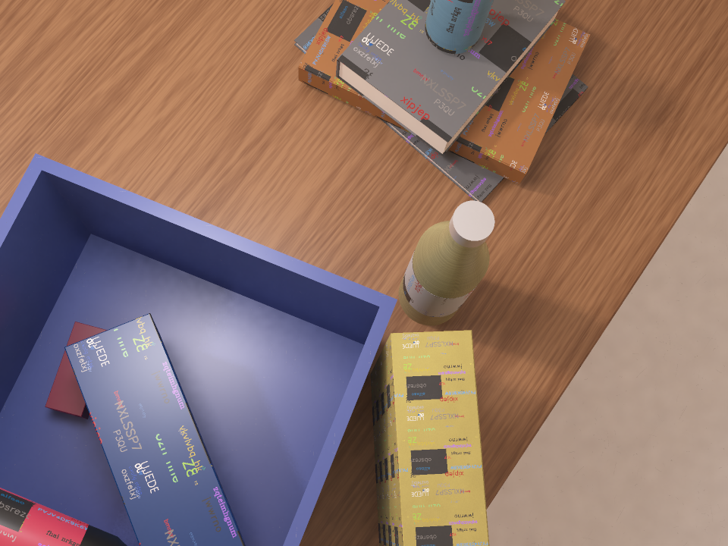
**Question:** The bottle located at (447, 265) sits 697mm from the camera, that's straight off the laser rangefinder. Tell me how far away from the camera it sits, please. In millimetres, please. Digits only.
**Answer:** 697

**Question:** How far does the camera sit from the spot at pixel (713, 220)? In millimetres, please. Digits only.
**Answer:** 1563

